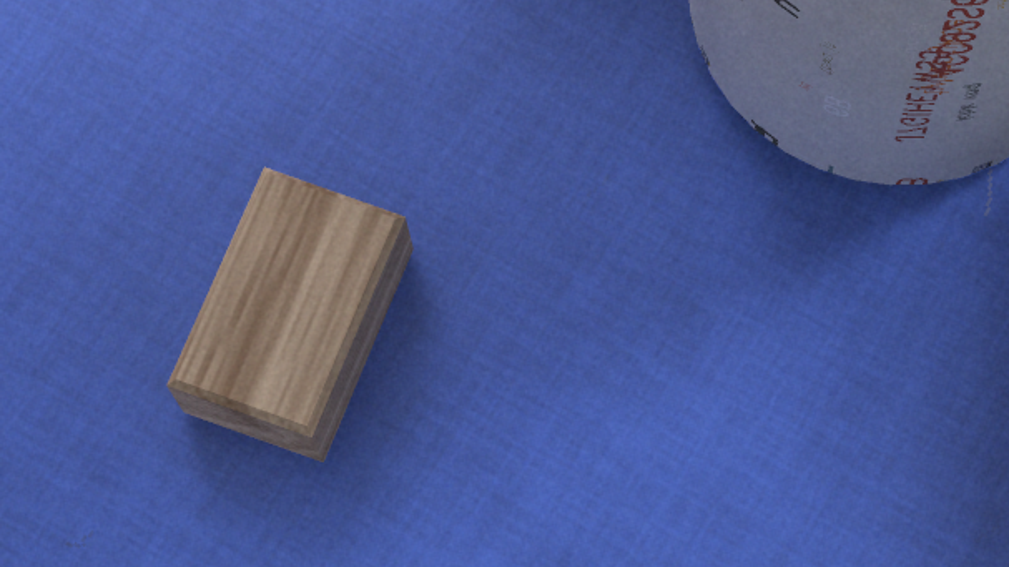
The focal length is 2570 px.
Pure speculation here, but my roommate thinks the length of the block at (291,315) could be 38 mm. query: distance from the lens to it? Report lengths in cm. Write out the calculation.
True size ≈ 4.2 cm
Endpoints: (241, 432), (341, 195)
Size in the image = √((341 - 241)² + (432 - 195)²) = 257 px
Distance = focal length × true size / size in the image = 2570 × 4.2 / 257 = 42.0 cm
